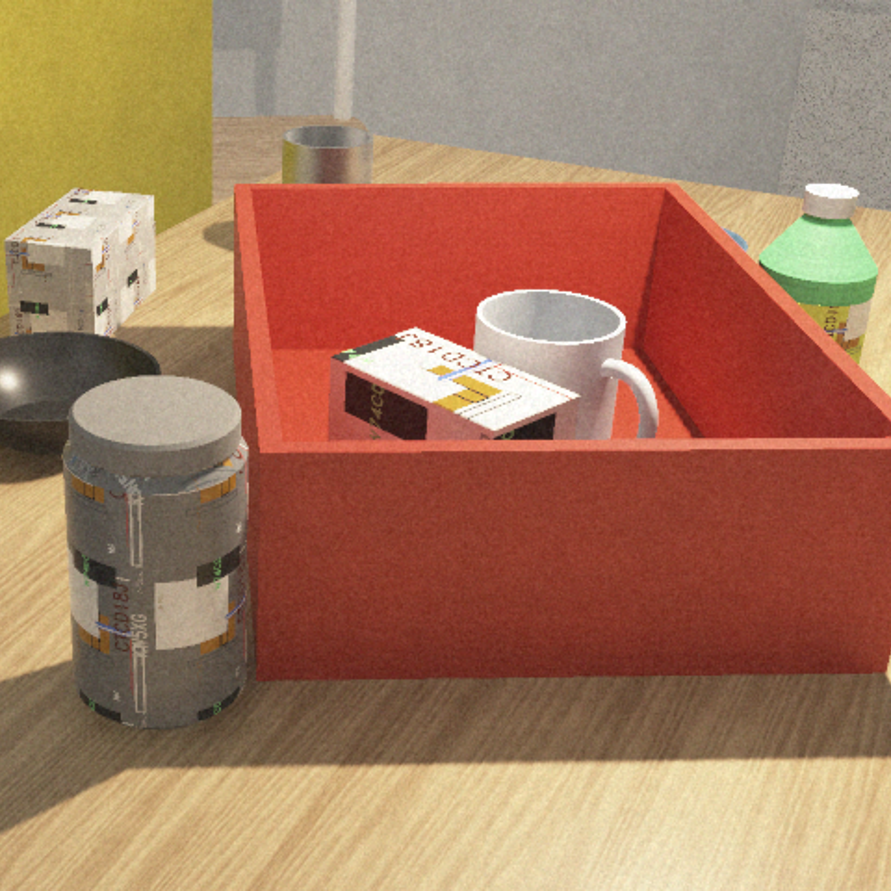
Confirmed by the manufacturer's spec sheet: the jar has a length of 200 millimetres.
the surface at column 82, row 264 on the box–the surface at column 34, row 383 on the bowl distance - 133 millimetres.
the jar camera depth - 800 millimetres.
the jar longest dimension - 200 millimetres.
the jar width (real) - 99 millimetres.
